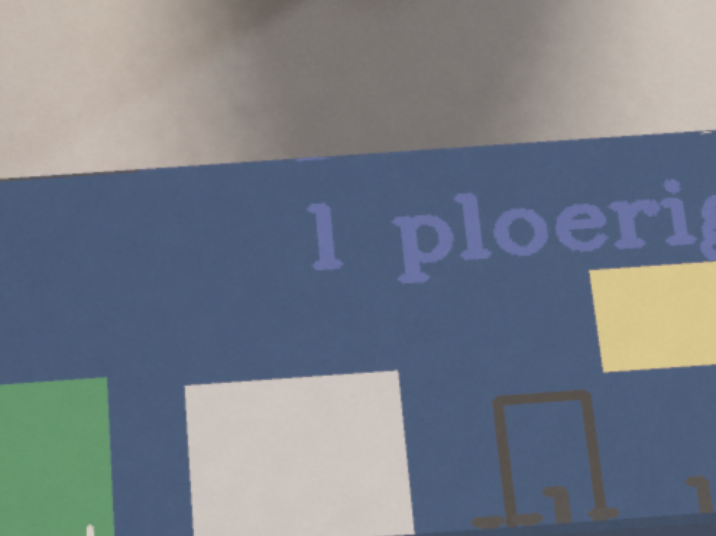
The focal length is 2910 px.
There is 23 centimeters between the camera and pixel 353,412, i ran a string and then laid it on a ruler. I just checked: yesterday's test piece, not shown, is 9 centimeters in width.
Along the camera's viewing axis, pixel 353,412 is 23 centimeters out.
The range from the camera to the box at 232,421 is 23 centimeters.
